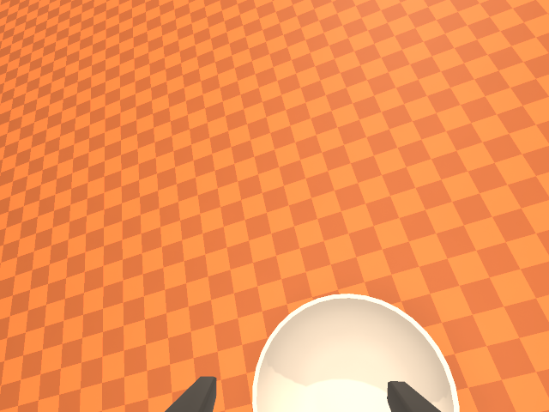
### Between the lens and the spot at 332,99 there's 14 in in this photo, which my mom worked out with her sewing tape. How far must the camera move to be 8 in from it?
That comes to 6 in.

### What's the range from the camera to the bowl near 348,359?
The depth is 10.1 in.

